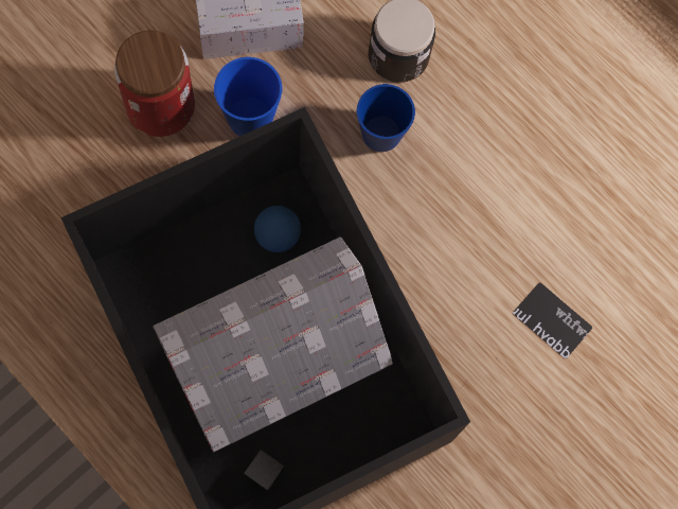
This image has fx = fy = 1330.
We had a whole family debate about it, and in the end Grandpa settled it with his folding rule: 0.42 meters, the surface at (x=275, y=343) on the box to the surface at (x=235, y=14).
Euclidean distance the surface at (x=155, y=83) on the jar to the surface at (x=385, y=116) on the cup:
0.28 meters
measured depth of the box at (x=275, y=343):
1.24 meters
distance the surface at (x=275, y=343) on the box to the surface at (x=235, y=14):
0.42 meters
